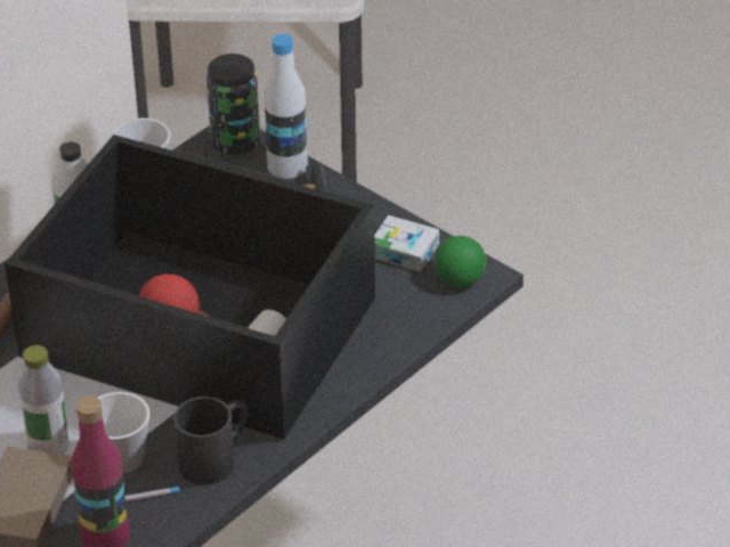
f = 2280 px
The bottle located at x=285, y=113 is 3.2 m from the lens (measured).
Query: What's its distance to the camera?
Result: 3.2 m.
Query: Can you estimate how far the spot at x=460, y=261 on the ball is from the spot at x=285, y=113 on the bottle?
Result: 0.35 m.
